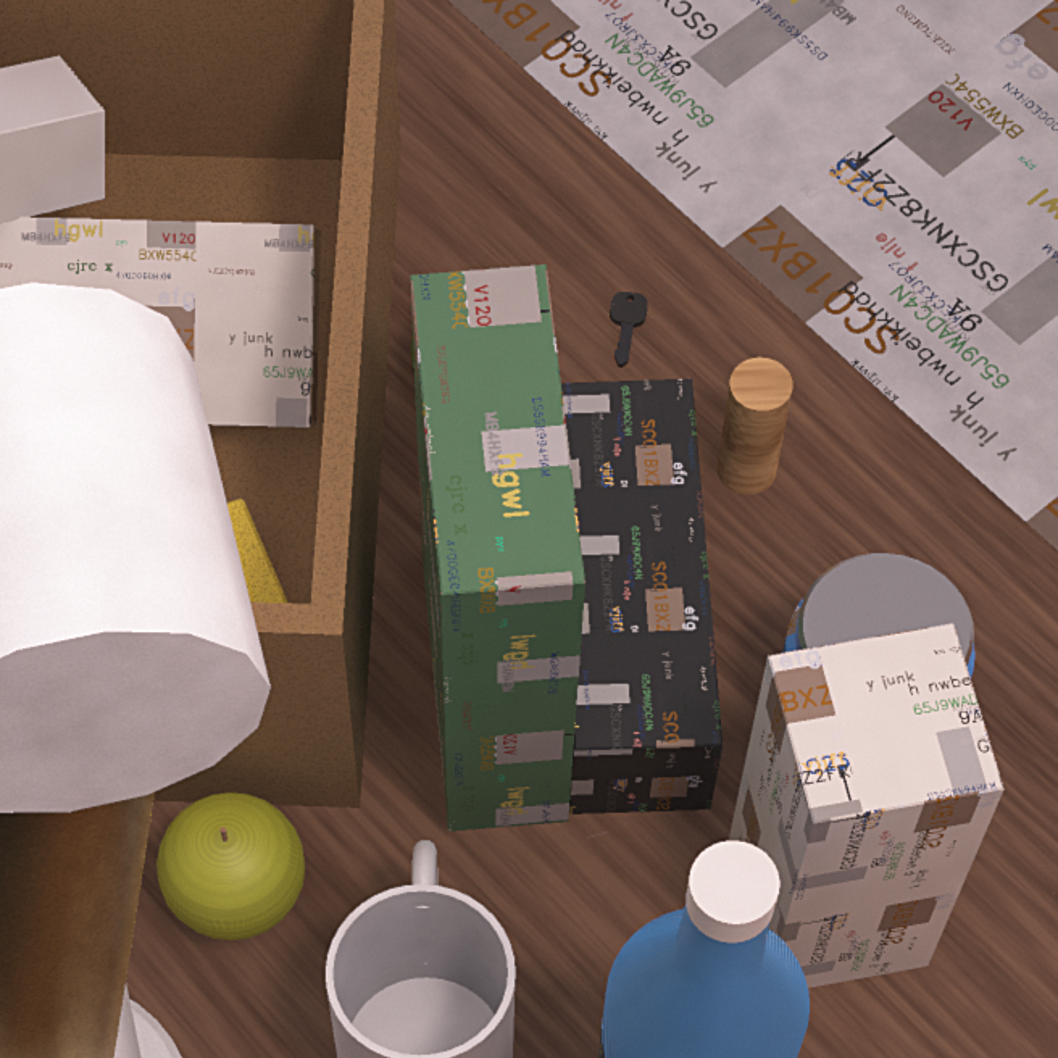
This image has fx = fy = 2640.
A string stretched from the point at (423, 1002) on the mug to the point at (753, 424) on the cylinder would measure 31.1 cm.
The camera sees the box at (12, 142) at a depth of 122.7 cm.
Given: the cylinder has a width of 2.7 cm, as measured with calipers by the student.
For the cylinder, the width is 2.7 cm.
